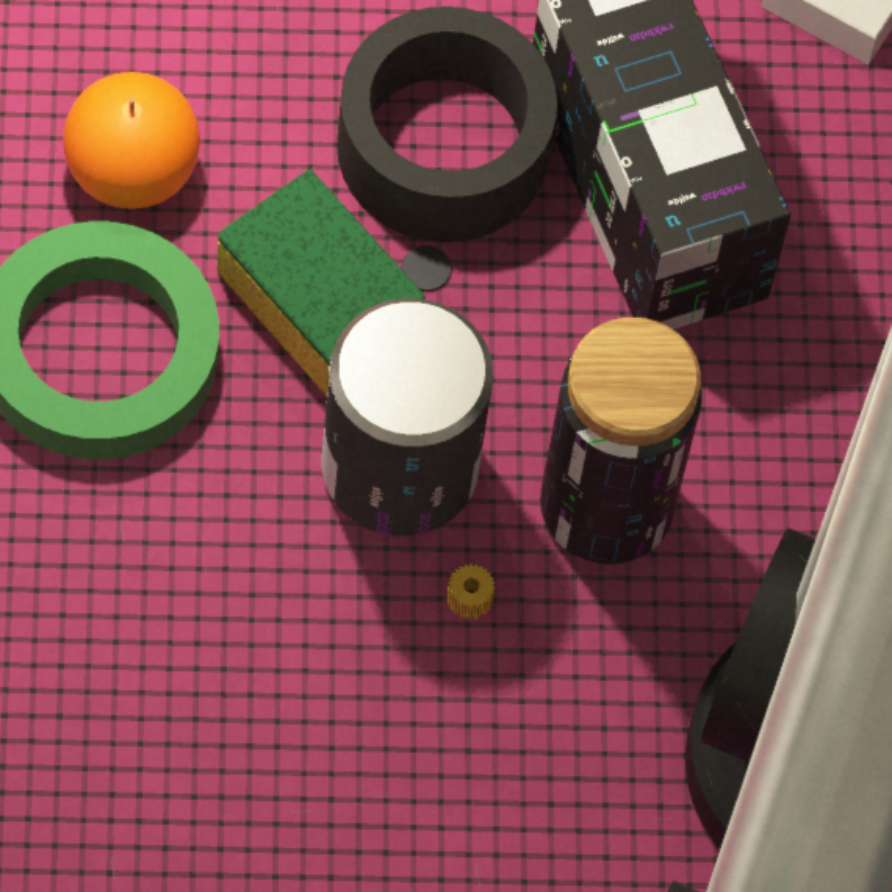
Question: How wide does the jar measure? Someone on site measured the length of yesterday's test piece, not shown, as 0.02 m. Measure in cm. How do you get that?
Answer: Distance ≈ 215.6 cm
Opposite edges: (554, 423), (687, 457)
Size in pixels = √((687 - 554)² + (457 - 423)²) = 137 px
Focal length ≈ 4830 px
Real size = distance × size in pixels / focal length = 215.6 × 137 / 4830 = 6.1 cm
